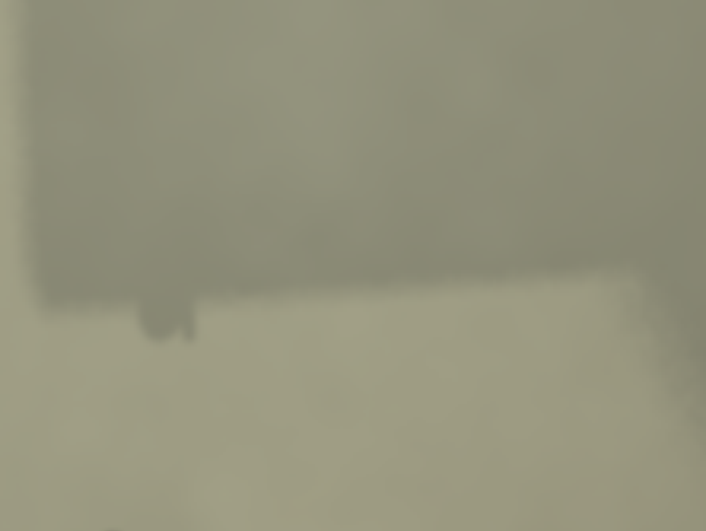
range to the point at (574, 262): 174 mm
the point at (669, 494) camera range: 176 mm
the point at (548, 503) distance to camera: 174 mm
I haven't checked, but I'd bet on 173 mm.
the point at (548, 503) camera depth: 174 mm
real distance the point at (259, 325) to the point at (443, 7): 83 mm
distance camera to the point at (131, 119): 169 mm
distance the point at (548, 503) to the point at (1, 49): 158 mm
